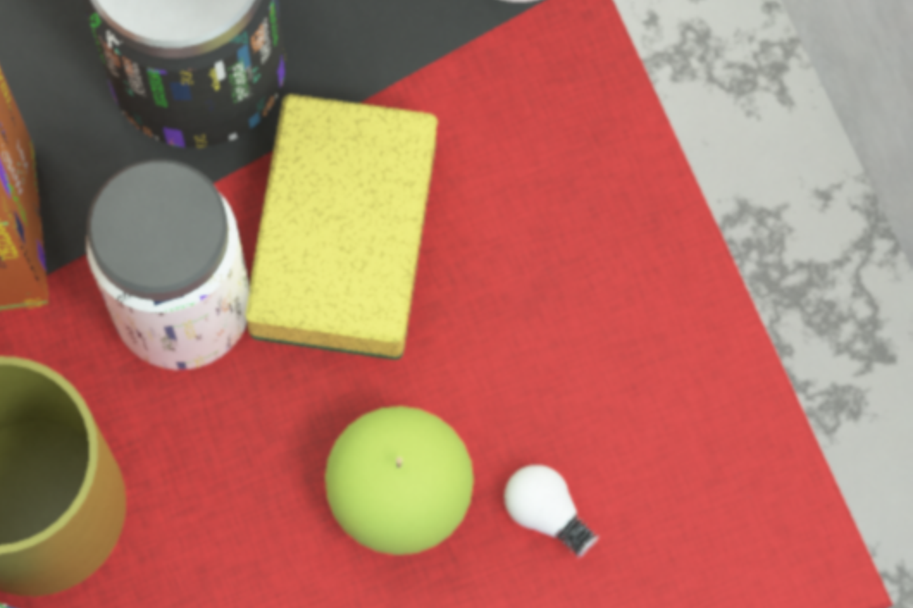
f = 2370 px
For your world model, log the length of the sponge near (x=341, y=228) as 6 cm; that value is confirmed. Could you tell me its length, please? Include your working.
True size ≈ 6.0 cm (your figure)
So the length is 6.0 cm.
